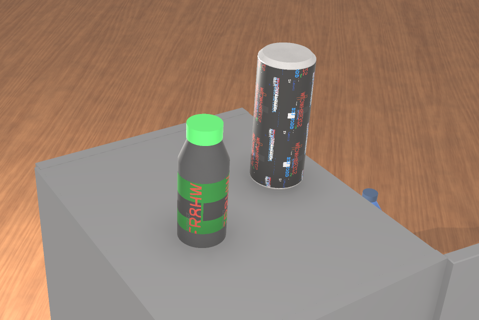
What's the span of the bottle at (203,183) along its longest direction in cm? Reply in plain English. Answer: It's about 11.6 centimeters long.
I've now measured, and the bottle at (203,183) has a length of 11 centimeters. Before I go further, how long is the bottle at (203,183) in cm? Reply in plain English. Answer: 11 centimeters end to end.
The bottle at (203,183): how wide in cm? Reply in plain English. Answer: 4 centimeters wide.
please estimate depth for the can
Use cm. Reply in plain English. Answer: That's 64.3 centimeters.
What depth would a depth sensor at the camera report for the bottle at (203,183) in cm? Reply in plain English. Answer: The camera is 57.7 centimeters from the bottle at (203,183).
